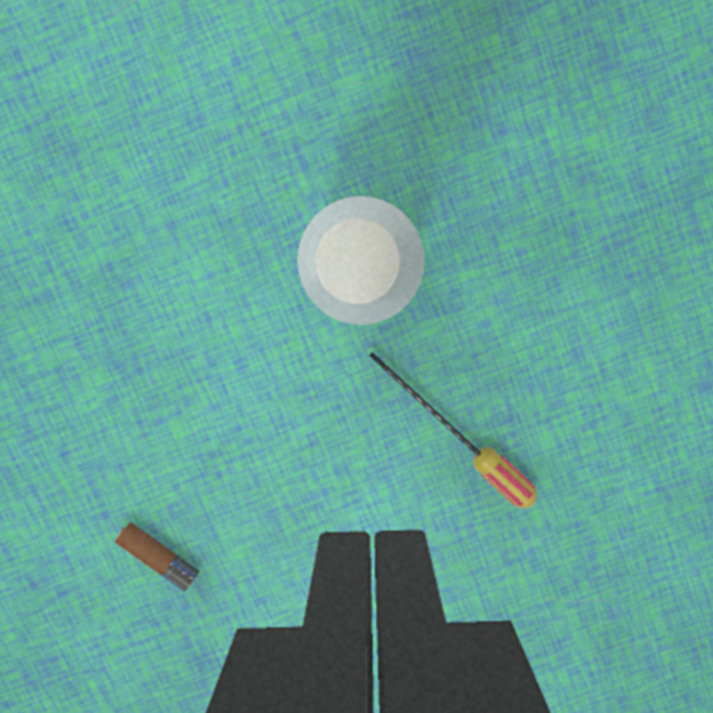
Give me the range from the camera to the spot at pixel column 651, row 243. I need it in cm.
36.2 centimeters
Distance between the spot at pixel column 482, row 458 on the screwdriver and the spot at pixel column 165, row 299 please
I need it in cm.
19.8 centimeters
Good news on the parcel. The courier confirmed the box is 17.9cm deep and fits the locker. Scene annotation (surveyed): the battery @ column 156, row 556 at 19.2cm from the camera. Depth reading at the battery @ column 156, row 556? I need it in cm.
19.2 centimeters
